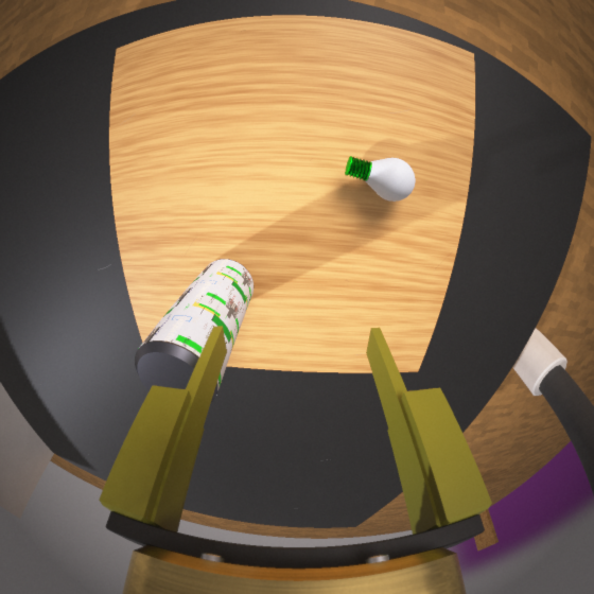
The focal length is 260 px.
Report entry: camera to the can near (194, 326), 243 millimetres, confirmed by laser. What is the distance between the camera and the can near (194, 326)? 243 millimetres
